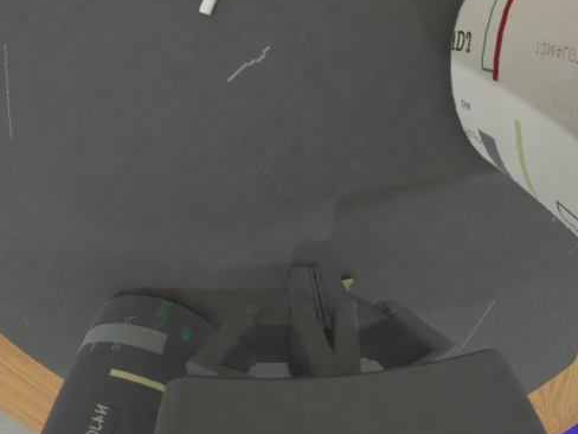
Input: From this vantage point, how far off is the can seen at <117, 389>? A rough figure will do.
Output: roughly 8 centimetres
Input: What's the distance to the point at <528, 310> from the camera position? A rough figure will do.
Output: roughly 15 centimetres
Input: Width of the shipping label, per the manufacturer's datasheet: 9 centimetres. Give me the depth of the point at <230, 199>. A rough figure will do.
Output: roughly 10 centimetres
